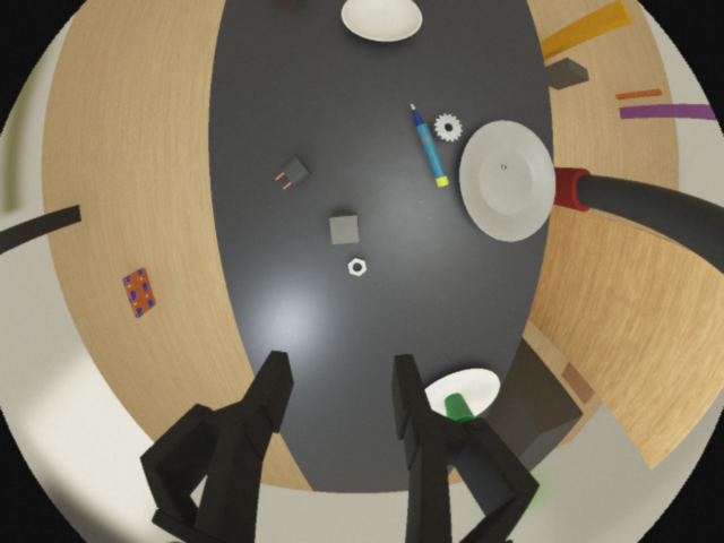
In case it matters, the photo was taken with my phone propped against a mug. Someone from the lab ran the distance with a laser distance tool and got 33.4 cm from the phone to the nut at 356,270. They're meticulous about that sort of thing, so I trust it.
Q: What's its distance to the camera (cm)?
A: 33.4 cm
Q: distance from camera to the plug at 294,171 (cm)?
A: about 27.1 cm
